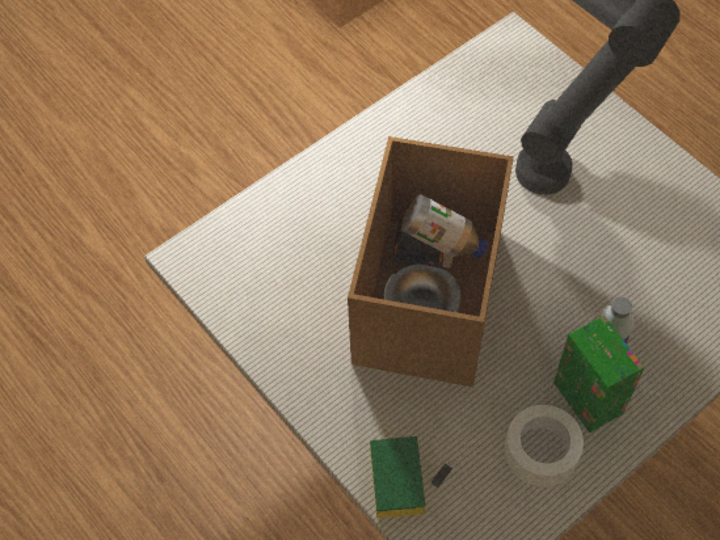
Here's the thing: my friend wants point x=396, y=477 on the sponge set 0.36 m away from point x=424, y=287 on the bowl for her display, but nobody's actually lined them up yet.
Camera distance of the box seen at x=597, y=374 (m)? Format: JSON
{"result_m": 1.59}
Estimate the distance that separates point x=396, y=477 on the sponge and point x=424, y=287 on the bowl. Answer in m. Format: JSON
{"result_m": 0.35}
